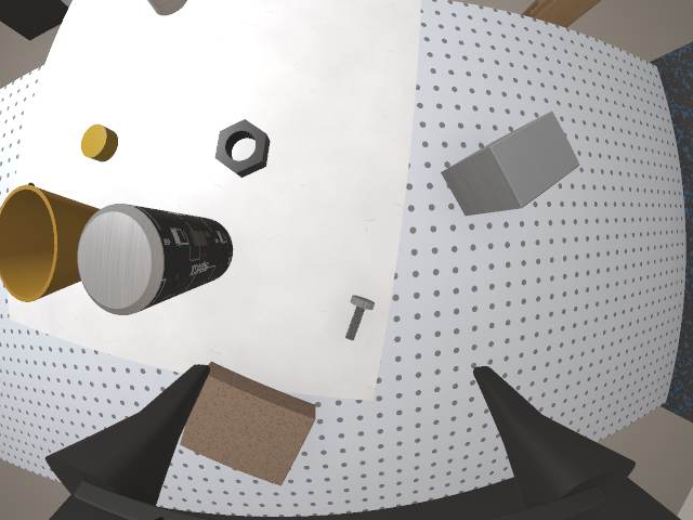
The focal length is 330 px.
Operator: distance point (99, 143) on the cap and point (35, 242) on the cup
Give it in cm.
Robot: About 10.3 centimetres.
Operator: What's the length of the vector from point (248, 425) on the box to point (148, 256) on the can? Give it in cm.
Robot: About 18.1 centimetres.
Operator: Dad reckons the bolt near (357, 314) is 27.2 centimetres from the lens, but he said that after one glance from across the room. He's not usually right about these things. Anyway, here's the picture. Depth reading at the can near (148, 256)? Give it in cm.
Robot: About 12.7 centimetres.
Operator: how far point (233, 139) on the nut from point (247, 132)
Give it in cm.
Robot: About 1.5 centimetres.
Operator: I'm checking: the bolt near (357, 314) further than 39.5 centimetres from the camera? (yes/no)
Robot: No.
